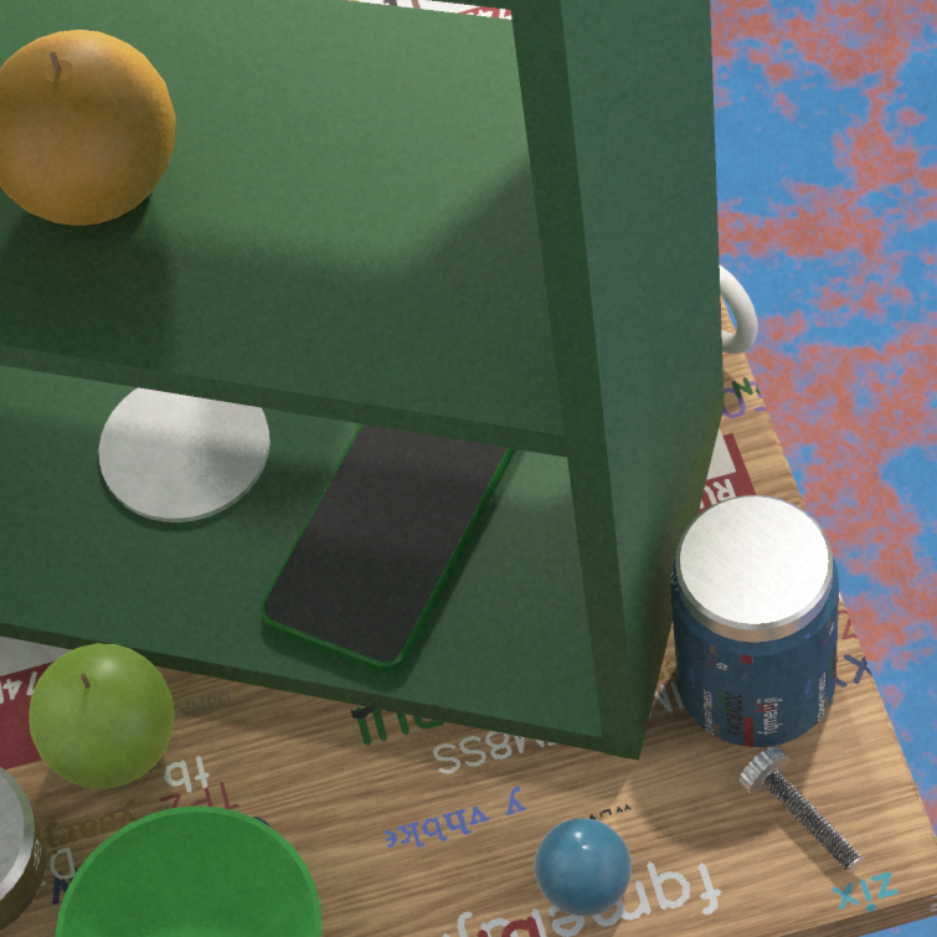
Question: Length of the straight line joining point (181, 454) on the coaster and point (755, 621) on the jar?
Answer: 329 millimeters

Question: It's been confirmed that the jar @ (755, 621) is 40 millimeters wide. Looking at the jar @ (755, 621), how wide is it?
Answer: 40 millimeters

